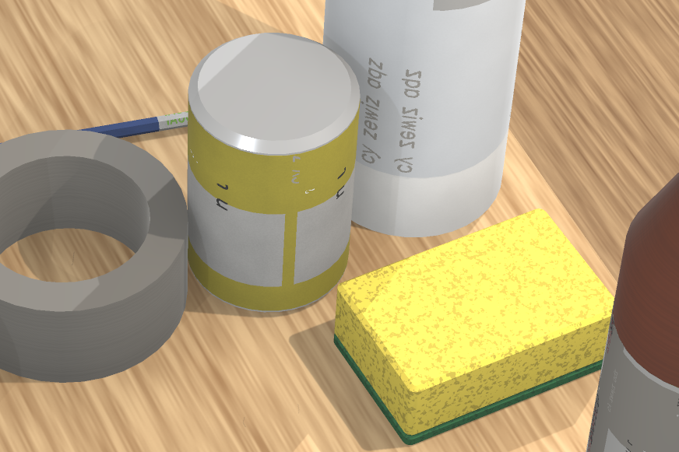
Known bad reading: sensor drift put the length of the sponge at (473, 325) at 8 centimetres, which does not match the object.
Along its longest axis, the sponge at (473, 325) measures 11 centimetres.
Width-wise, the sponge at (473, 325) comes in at 8 centimetres.
